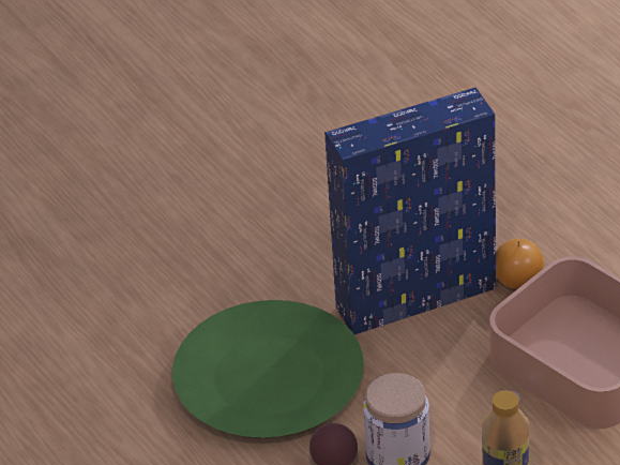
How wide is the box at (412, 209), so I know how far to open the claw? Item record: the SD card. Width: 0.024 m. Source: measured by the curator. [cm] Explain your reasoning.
Distance from the camera ≈ 312.9 cm
Edge pixels: (329, 216), (495, 205)
Span in the image = √((495 − 329)² + (216 − 205)²) = 166 px
Focal length ≈ 2590 px
Physical span = distance from the camera × span in the image ÷ focal length = 312.9 × 166 ÷ 2590 = 20.1 cm
